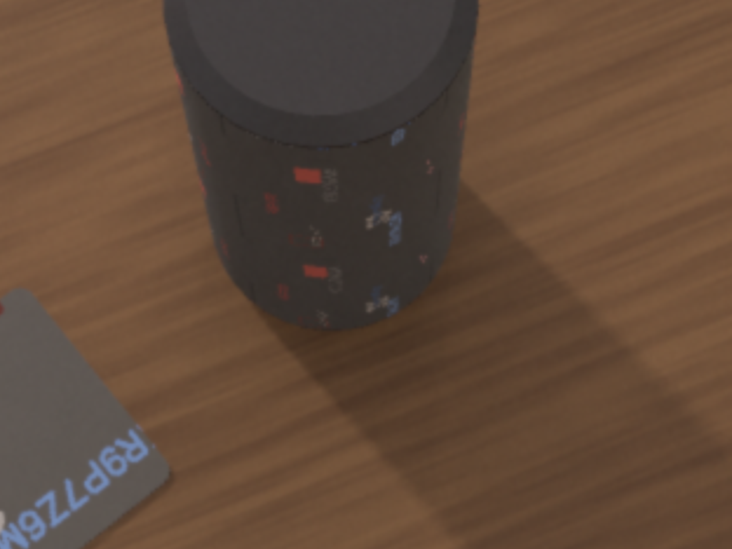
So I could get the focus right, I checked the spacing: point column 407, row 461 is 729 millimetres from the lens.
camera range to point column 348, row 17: 567 millimetres.
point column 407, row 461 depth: 729 millimetres.
